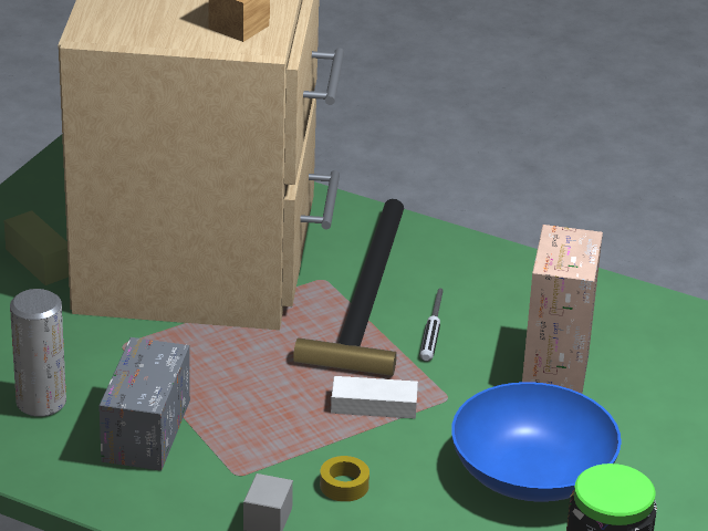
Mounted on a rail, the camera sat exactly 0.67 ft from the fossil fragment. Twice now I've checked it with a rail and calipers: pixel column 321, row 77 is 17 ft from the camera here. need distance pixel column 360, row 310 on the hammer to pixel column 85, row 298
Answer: I get 1.2 ft.
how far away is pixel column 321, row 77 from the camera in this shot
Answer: The depth is 17 ft.
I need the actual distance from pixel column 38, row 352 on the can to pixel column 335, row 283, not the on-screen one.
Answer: I get 1.6 ft.
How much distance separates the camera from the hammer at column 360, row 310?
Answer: Depth: 9.5 ft.
